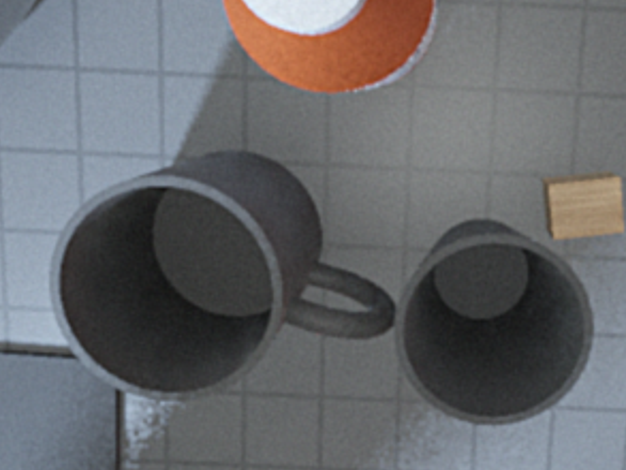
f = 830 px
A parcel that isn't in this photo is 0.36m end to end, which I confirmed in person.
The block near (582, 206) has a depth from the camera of 0.313m.
